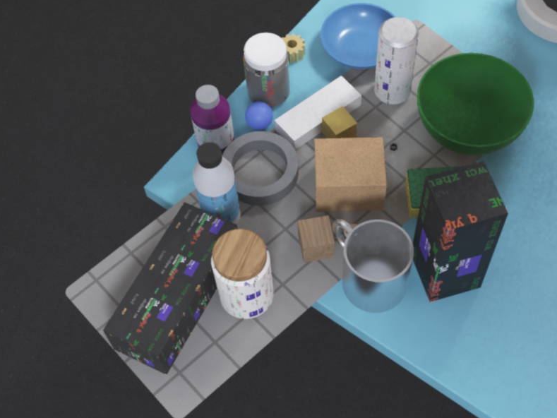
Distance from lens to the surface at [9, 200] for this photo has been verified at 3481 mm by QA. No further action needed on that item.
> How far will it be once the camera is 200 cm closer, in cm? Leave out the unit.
148.1
